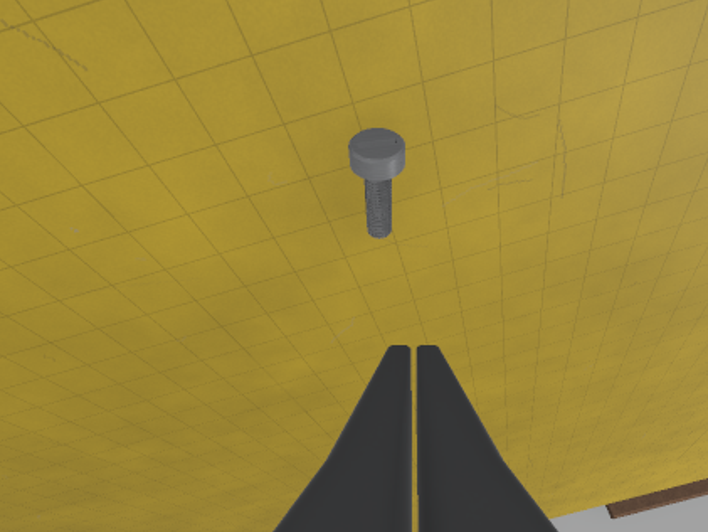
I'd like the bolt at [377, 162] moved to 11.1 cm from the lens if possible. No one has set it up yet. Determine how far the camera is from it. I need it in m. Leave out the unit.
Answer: 0.123
